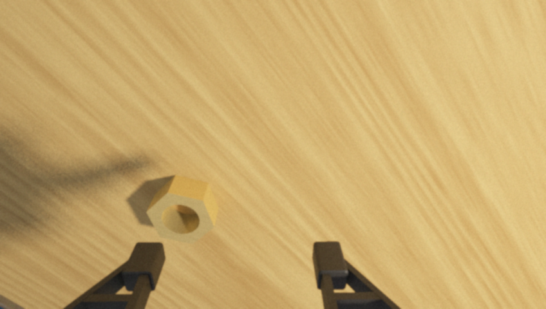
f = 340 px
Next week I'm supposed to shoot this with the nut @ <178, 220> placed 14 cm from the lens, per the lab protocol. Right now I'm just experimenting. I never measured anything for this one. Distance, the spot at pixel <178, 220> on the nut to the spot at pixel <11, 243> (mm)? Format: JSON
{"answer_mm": 136}
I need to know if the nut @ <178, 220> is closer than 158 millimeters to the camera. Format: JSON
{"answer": false}
